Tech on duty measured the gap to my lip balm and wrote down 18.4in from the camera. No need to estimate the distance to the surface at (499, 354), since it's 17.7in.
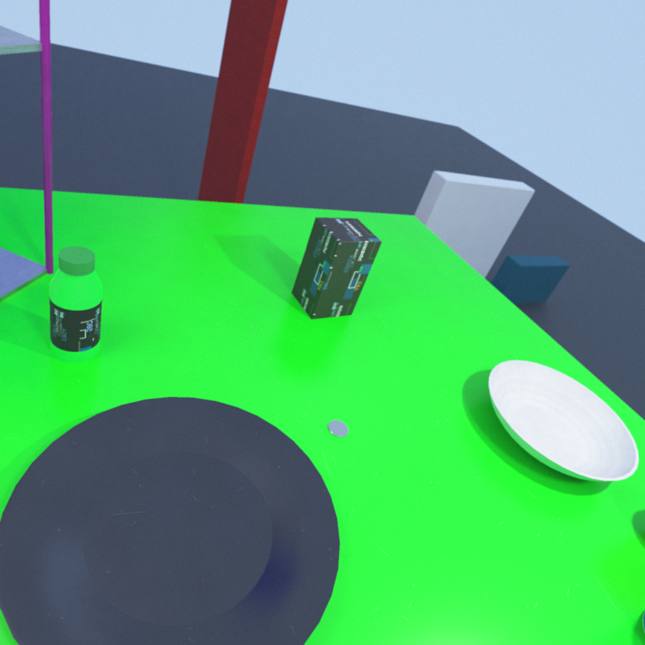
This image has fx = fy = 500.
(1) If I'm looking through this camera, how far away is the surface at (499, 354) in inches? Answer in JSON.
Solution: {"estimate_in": 17.7}
